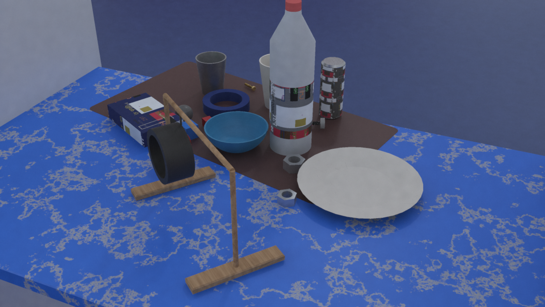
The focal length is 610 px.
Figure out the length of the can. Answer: 141 mm
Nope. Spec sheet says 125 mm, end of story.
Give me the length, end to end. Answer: 125 mm
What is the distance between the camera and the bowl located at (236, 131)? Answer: 1168 mm
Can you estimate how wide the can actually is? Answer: 46 mm
